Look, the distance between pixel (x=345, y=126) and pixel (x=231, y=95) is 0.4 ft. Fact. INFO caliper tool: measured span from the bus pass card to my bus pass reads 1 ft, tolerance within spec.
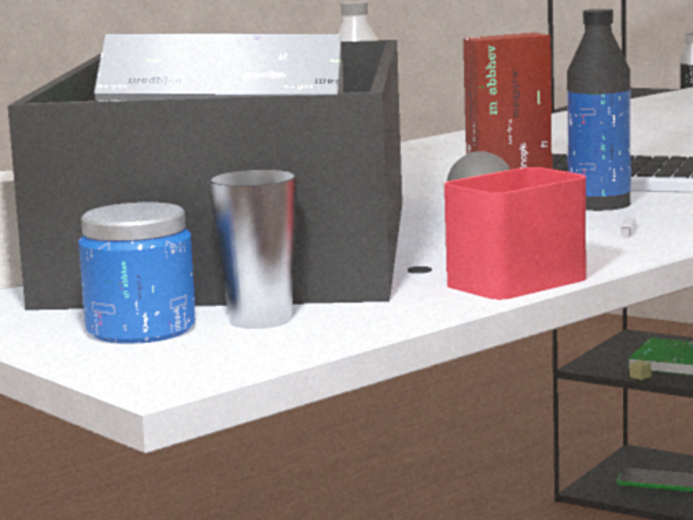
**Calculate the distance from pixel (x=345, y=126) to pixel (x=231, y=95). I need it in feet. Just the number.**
0.4

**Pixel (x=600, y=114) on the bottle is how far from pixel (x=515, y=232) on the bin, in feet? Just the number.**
1.5

